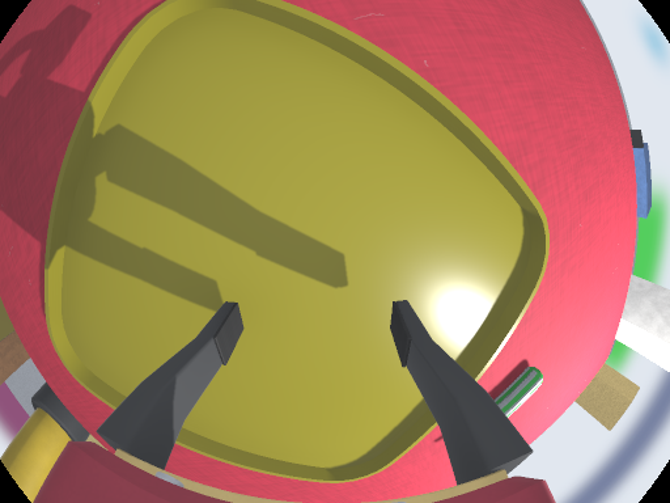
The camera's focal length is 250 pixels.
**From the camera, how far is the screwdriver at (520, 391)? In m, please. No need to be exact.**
0.16

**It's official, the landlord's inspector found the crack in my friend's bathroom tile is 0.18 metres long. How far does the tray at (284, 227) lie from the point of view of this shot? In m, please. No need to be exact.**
0.11

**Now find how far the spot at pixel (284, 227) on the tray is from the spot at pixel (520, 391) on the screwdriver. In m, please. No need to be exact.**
0.26

